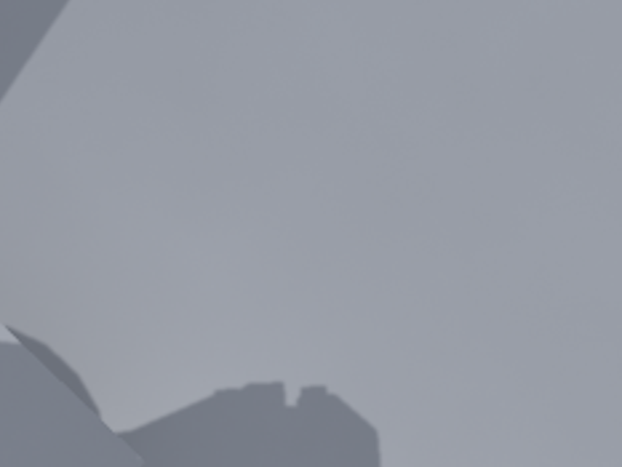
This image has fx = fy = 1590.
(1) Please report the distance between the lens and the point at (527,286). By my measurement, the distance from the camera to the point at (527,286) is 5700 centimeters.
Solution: Roughly 34.4 centimeters. The 5700 centimeters figure must have the wrong number or unit.
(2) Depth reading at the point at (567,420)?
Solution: 34.3 centimeters
